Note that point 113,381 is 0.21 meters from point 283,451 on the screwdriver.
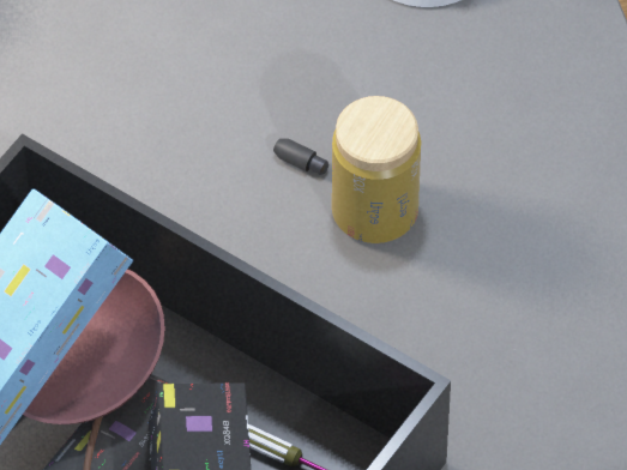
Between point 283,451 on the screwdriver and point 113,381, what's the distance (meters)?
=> 0.21 meters
